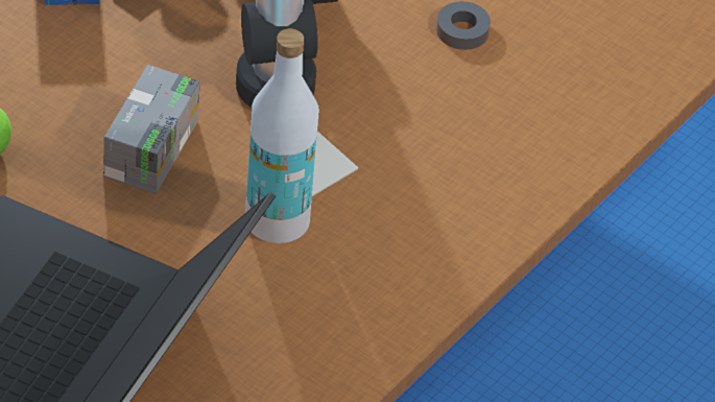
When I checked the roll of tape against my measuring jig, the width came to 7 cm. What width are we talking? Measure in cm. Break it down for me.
Real size = 7.0 cm (from the question)
No estimate is needed, so the answer is 7.0 cm.
